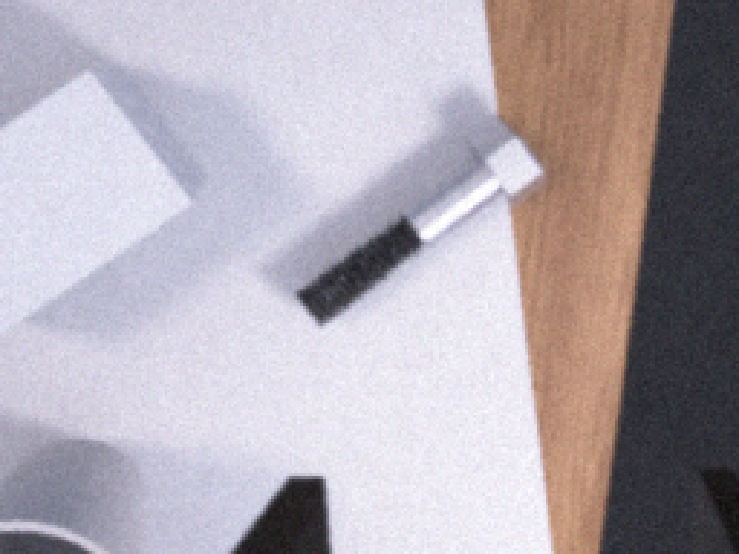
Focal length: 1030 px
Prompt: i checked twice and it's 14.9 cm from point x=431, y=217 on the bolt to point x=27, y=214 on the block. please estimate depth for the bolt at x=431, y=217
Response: 41.9 cm

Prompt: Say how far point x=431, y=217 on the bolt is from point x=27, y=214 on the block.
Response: 14.9 cm

